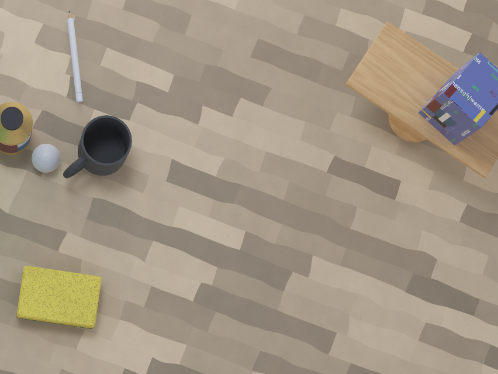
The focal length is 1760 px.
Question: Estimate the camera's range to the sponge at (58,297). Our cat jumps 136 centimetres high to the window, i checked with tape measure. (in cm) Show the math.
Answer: Physical size ~ 7.1 cm
Edge pixels: (55, 323), (62, 271)
Apparent size = sqrt((62 - 55)**2 + (323 - 271)**2) = 52 px
Depth = focal length * physical size / apparent size = 1760 * 7.1 / 52 = 240.3 cm
